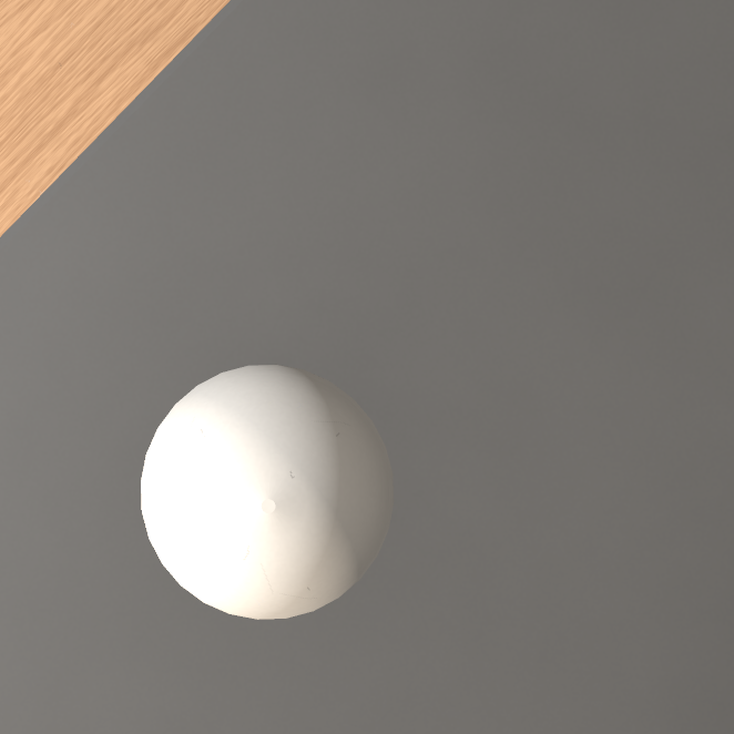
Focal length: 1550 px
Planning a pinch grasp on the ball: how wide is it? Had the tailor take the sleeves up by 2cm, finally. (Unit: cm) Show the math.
Depth ≈ 25.4 cm
Edge pixels: (141, 492), (393, 492)
Span in pixels = 393 - 141 = 252 px
Real span = depth · span in pixels / focal length = 25.4 · 252 / 1550 = 4.1 cm
